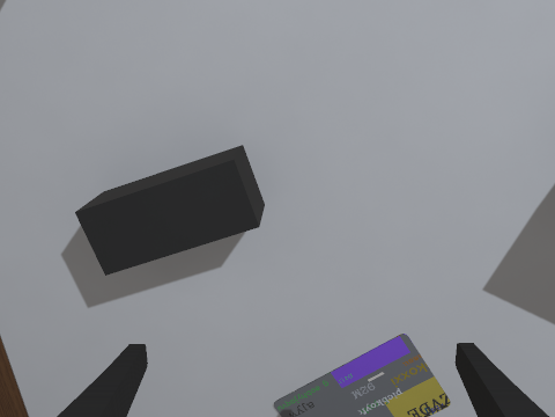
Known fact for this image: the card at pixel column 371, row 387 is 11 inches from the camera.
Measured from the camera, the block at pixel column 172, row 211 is 9 inches away.
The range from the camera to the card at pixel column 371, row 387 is 11 inches.
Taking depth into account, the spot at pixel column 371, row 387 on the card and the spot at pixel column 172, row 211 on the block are 6 inches apart.
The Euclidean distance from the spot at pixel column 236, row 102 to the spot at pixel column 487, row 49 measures 5 inches.
